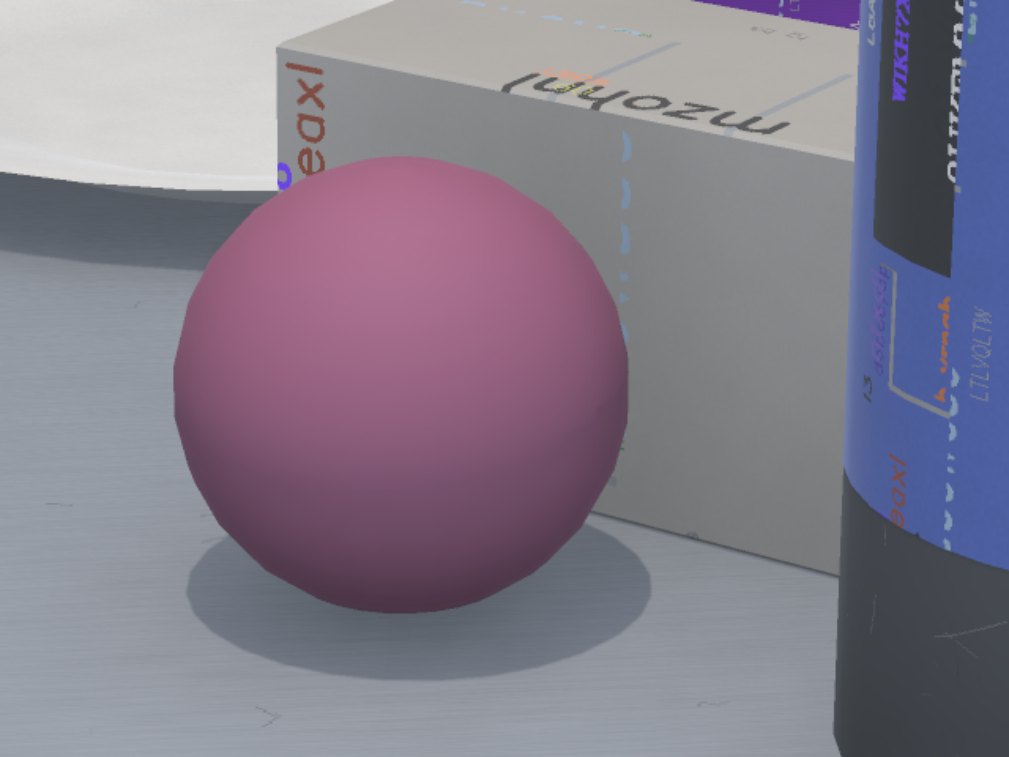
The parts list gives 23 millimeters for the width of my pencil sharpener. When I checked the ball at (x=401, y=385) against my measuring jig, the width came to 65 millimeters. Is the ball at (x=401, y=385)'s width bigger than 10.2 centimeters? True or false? False
